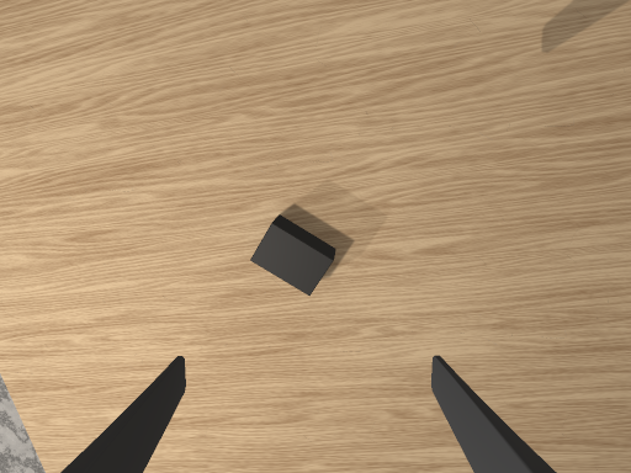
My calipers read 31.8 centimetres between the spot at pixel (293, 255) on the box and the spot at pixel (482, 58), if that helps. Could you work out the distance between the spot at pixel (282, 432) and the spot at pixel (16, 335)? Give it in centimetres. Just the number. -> 47.4
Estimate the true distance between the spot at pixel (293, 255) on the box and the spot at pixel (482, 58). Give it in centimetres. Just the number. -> 31.8
